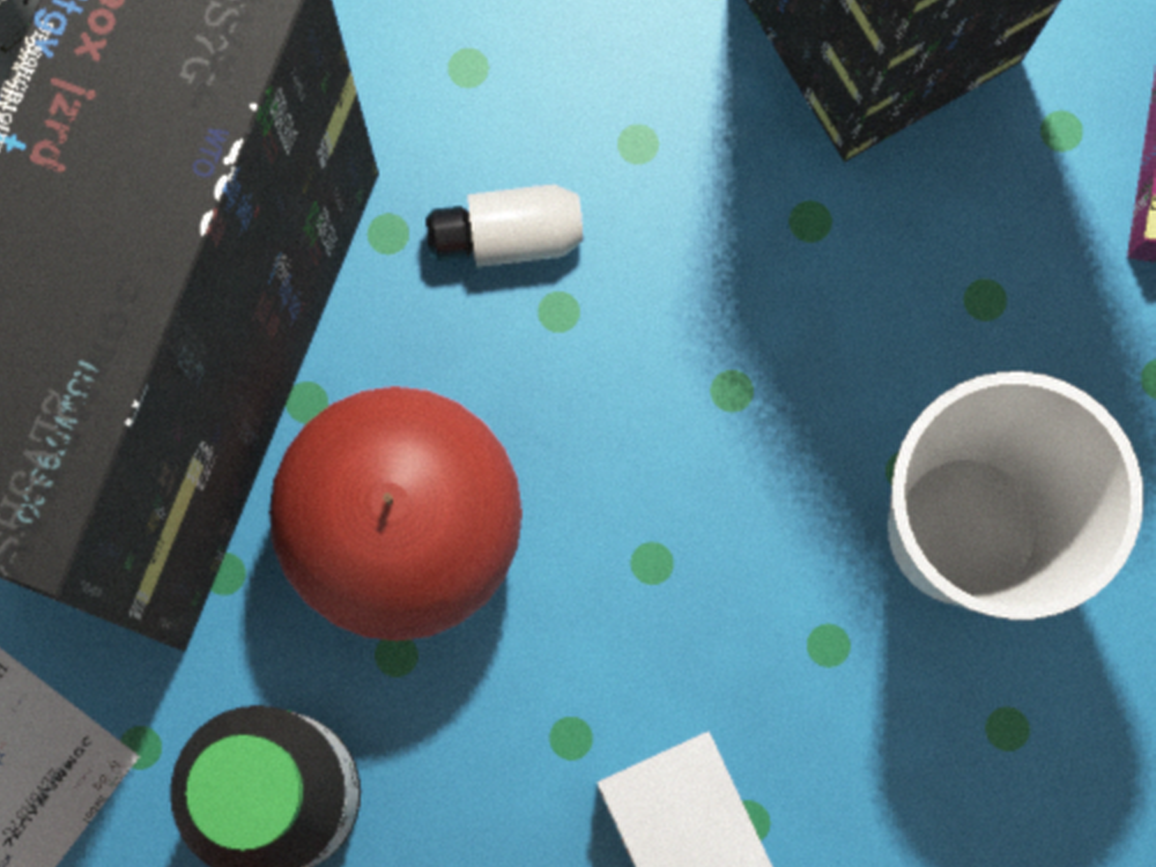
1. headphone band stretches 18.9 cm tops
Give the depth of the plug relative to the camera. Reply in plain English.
Around 84.9 cm.
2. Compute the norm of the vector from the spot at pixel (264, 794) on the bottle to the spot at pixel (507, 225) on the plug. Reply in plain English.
About 20.5 cm.
